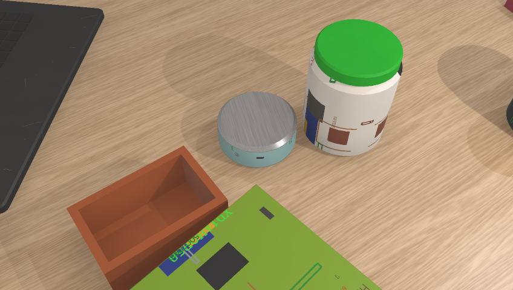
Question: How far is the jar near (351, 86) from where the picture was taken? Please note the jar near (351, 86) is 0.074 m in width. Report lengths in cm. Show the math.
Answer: Physical size = 7.4 cm (your figure)
Edge pixels: (308, 73), (392, 100)
Size in the image = √((392 - 308)² + (100 - 73)²) = 88 px
Focal length ≈ 500 px
Depth = focal length · physical size / size in the image = 500 · 7.4 / 88 = 42.0 cm
